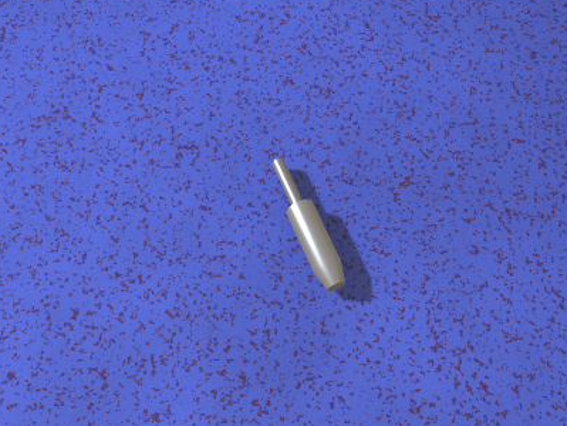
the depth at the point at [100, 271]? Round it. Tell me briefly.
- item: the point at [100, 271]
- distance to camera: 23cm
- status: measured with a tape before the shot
23cm.
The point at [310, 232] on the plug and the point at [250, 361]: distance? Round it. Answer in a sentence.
I get 4cm.
